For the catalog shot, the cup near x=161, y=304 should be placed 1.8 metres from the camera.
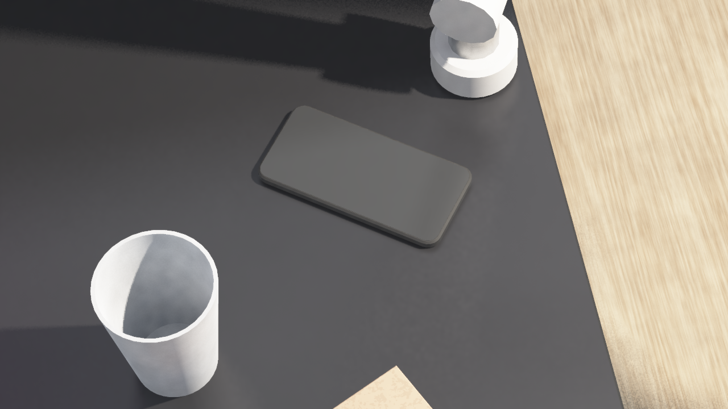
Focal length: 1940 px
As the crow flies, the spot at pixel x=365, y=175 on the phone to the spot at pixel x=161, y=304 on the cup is 0.2 metres.
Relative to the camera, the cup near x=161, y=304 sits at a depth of 1.4 metres.
